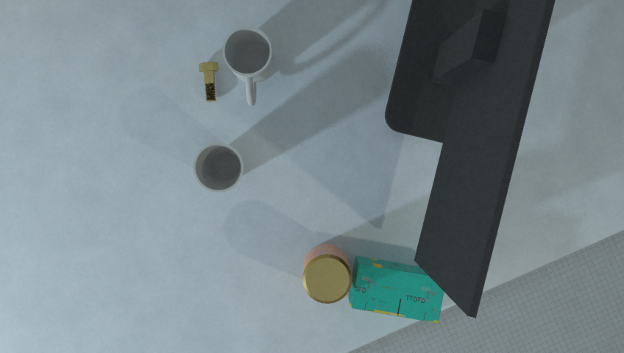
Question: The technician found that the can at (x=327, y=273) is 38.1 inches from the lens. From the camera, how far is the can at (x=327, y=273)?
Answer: 38.1 inches

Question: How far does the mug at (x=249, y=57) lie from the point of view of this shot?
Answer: about 42.4 inches

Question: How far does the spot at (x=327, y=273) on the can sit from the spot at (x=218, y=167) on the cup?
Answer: about 9.5 inches

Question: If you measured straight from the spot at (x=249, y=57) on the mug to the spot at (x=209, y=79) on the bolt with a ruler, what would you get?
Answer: about 2.7 inches

